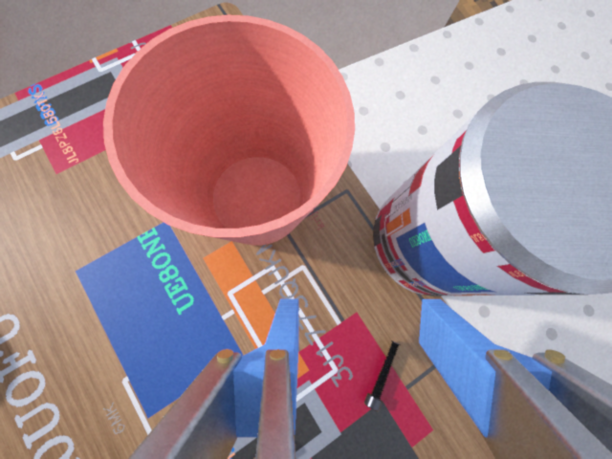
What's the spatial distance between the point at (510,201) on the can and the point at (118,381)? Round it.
21 centimetres
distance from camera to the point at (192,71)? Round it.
13 centimetres
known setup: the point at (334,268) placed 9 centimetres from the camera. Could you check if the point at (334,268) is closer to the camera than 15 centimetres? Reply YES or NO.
YES
